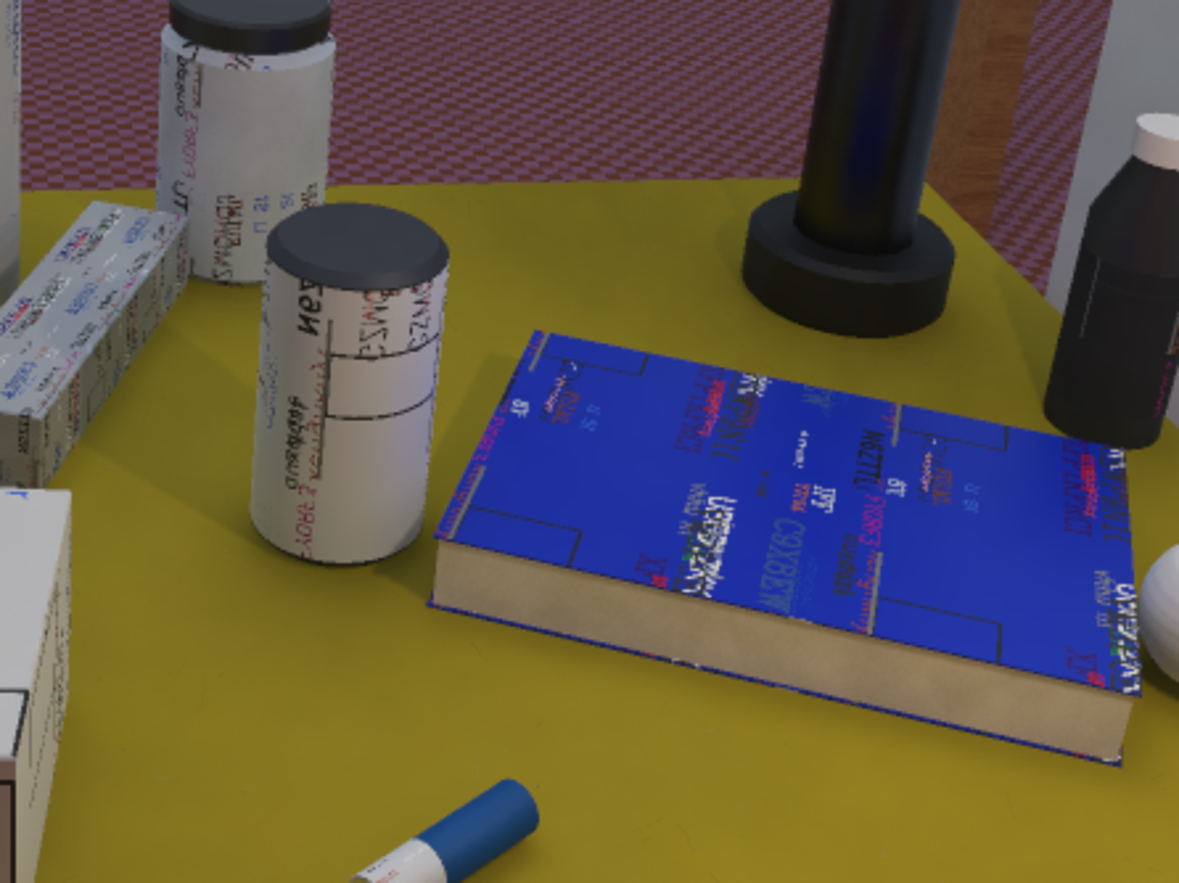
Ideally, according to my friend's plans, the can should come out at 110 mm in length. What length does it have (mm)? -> 133 mm
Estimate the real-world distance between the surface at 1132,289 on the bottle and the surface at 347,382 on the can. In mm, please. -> 351 mm
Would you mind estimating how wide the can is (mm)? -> 64 mm
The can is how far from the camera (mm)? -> 735 mm
